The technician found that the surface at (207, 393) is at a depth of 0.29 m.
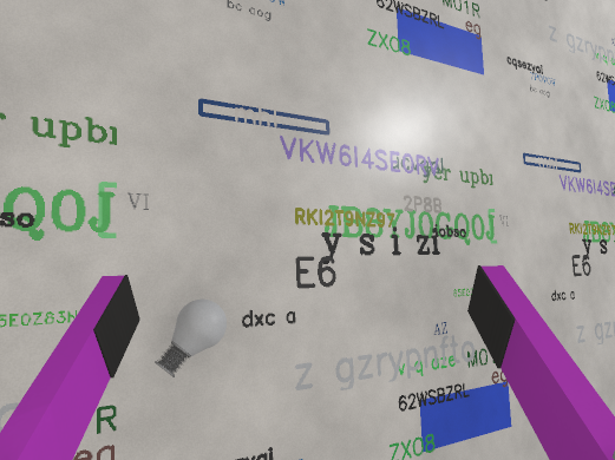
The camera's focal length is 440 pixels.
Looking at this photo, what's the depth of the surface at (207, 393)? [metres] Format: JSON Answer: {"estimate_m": 0.29}
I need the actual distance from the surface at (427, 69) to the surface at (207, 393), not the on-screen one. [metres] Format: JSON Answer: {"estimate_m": 0.36}
